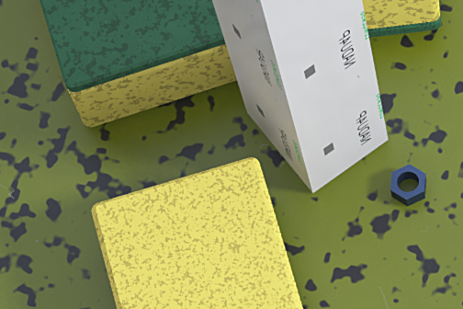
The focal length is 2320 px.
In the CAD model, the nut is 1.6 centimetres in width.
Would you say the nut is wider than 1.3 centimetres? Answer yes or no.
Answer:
yes
